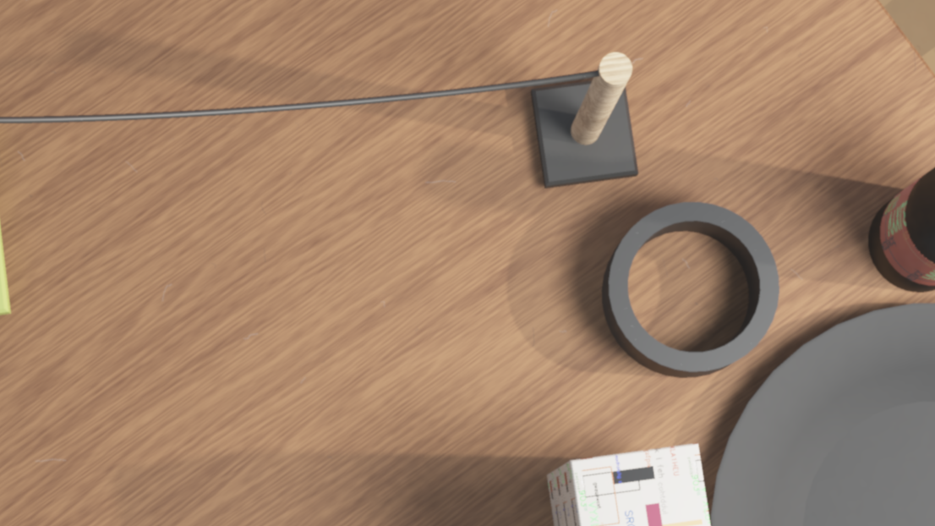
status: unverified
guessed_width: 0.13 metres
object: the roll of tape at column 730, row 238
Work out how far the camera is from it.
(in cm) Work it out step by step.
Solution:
Real span ≈ 9.7 cm
Endpoints: (624, 238), (757, 343)
Span in the image = √((757 − 624)² + (343 − 238)²) = 169 px
Focal length ≈ 2830 px
Distance from the camera = focal length × real span ÷ span in the image = 2830 × 9.7 ÷ 169 = 162.4 cm
